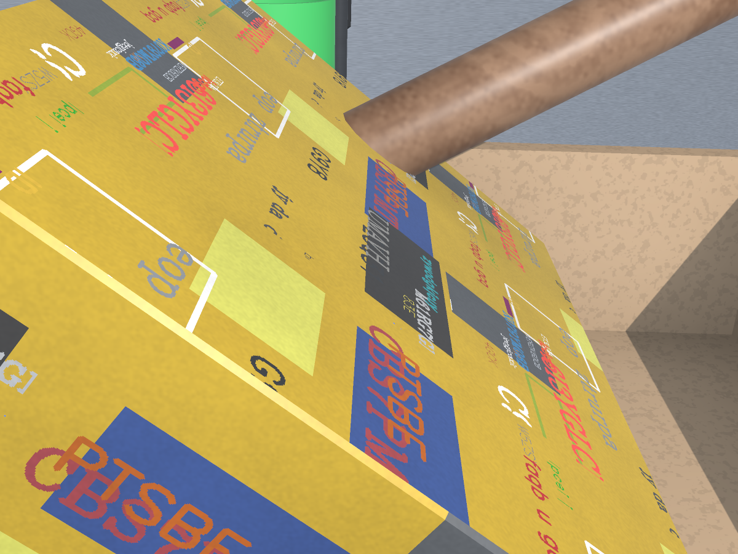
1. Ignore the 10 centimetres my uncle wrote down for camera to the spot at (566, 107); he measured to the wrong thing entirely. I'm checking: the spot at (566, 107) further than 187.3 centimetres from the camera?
yes
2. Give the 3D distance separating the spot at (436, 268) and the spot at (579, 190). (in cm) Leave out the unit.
14.6
